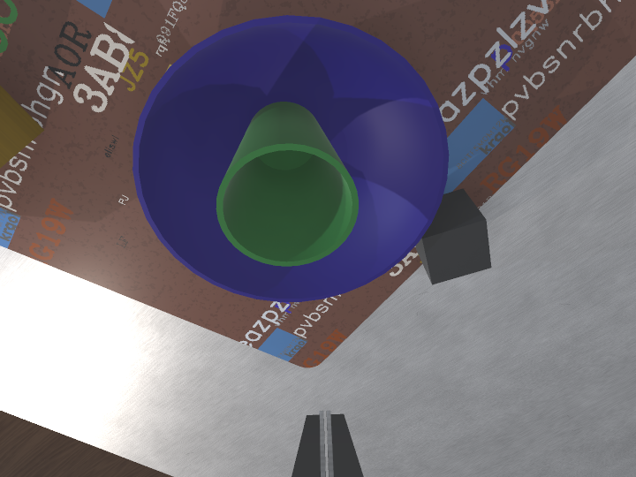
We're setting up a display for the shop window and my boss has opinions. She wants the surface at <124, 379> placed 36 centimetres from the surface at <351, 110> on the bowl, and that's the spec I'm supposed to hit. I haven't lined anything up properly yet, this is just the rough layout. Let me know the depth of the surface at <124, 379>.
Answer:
40 centimetres
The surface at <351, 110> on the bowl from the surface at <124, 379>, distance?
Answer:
31.2 centimetres
